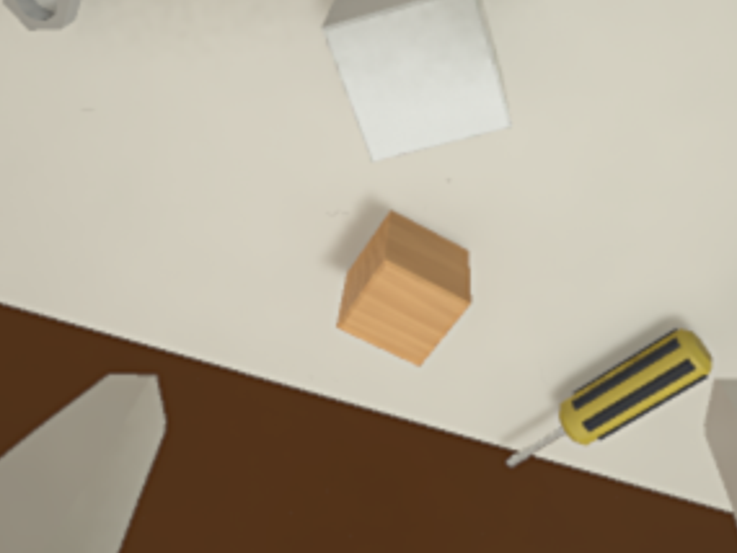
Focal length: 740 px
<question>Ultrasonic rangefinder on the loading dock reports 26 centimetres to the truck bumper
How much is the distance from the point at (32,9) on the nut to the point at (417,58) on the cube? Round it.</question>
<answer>It comes to 13 centimetres.</answer>
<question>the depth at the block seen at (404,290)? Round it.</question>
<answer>Somewhere near 26 centimetres.</answer>
